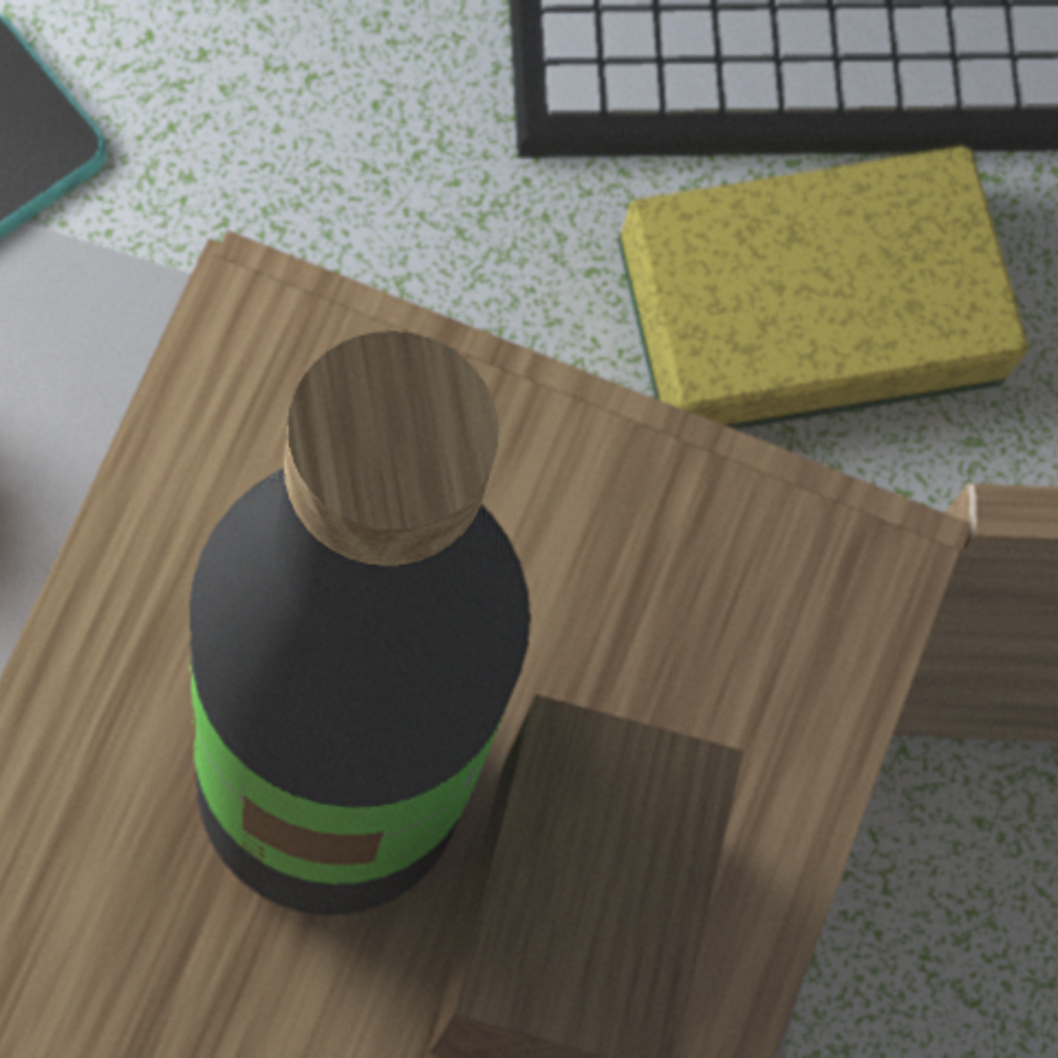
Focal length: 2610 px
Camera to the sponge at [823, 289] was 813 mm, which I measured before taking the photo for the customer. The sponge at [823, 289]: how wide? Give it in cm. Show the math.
Depth = 81.3 cm (your figure)
Edge pixels: (804, 173), (842, 411)
Span in pixels = sqrt((842 - 804)^2 + (411 - 173)^2) = 241 px
Actual span = depth * span in pixels / focal length = 81.3 * 241 / 2610 = 7.5 cm
